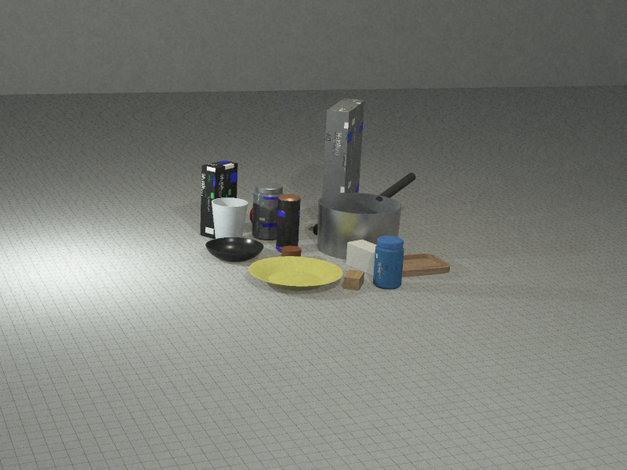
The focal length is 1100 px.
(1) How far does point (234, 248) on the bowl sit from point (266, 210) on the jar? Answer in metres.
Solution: About 0.14 m, straight-line.
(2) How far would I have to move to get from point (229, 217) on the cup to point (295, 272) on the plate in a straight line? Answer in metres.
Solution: Close to 0.25 m.
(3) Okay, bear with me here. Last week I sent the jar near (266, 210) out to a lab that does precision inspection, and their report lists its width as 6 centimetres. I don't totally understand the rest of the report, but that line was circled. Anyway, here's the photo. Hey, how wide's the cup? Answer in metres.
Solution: 0.07 m
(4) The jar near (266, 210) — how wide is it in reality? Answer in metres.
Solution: The answer is 0.06 m.
